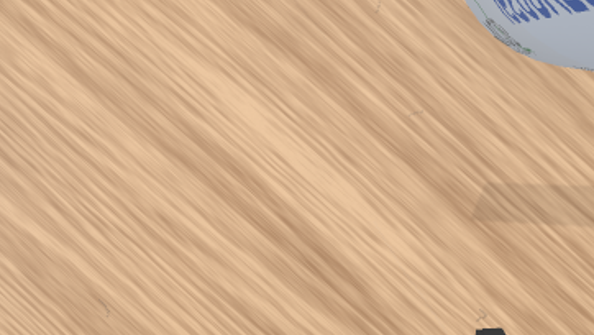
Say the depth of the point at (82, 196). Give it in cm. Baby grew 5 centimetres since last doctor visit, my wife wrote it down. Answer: 19
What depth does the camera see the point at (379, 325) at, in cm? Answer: 18
